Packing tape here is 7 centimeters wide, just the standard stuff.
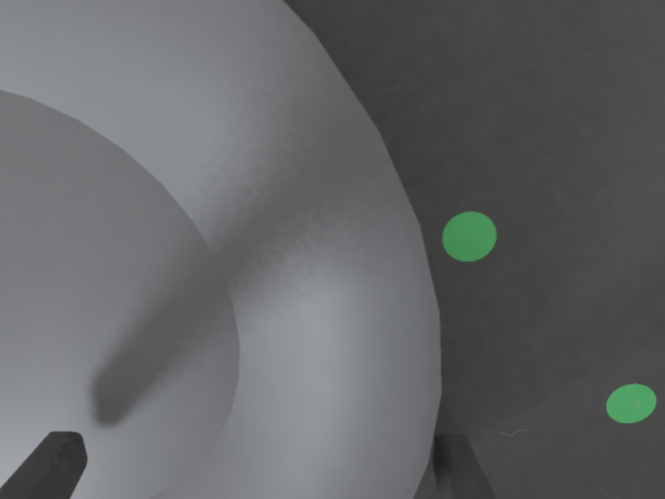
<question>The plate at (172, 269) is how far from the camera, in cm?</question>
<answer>The depth is 10.6 centimeters.</answer>
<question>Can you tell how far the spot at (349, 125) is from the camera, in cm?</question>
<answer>Estimated at 7.9 centimeters.</answer>
